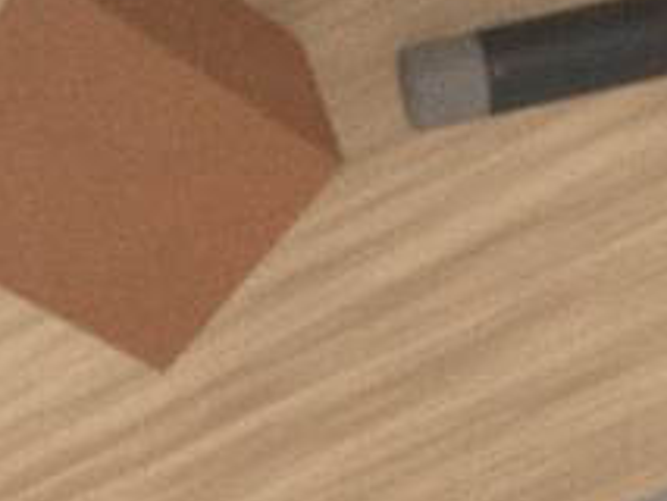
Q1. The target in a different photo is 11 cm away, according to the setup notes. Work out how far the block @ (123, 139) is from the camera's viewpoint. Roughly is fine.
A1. 18 cm

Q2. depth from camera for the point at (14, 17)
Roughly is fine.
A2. 20 cm

